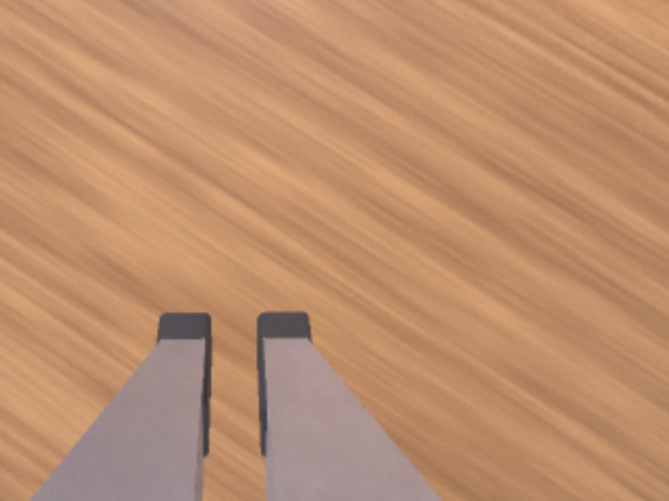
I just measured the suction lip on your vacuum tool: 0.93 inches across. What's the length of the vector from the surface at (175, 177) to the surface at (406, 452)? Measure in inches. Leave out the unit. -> 4.4
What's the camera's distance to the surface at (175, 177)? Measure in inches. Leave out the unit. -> 11
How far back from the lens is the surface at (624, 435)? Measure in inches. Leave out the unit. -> 11
